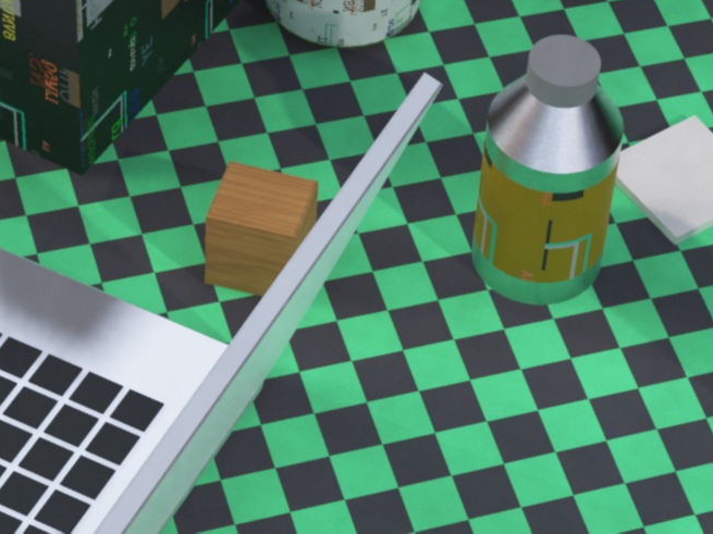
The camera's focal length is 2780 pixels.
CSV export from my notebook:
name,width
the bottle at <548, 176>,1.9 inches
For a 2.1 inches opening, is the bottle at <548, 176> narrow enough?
yes
